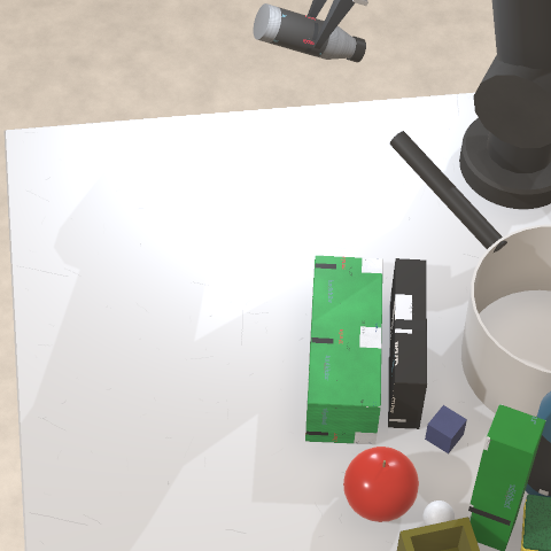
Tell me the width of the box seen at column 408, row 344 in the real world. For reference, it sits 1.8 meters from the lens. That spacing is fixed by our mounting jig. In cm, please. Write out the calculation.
Distance = 180.0 cm (from the question)
Endpoints: (389, 343), (426, 343)
Size in the image = 426 − 389 = 37 px
Focal length ≈ 1490 px
Physical size = distance × size in the image ÷ focal length = 180.0 × 37 ÷ 1490 = 4.5 cm
